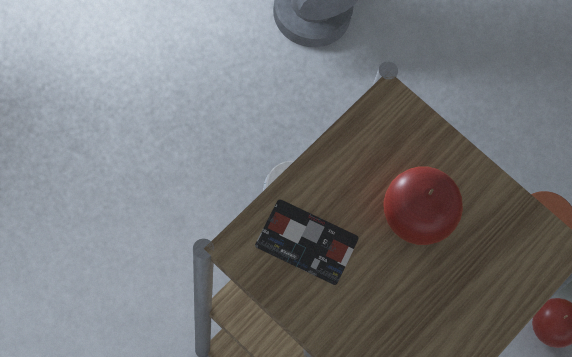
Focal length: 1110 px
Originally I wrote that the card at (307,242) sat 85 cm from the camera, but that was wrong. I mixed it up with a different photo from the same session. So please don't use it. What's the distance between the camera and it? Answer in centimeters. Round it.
Depth: 105 cm.
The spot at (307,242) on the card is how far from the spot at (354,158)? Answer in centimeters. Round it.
Around 10 cm, point to point.
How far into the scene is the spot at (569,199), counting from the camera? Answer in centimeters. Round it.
I'd estimate 161 cm.
